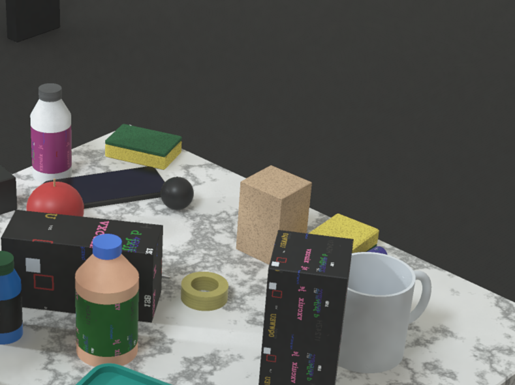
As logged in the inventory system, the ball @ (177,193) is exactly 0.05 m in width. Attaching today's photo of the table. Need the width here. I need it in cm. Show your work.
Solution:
Actual span ≈ 5.0 cm (from the question)
Answer: 5.0 cm
